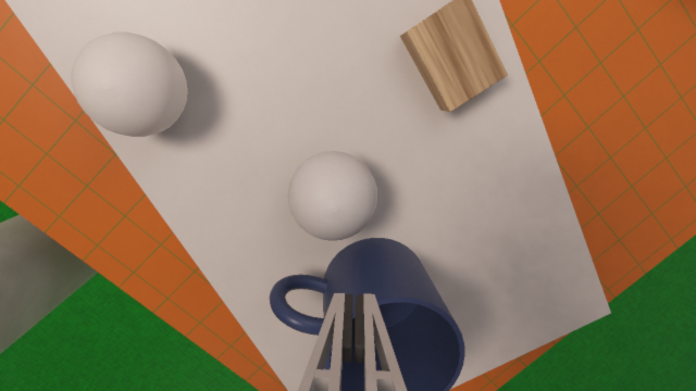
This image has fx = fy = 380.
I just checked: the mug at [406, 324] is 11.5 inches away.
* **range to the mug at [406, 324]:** 11.5 inches
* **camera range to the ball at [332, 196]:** 8.4 inches
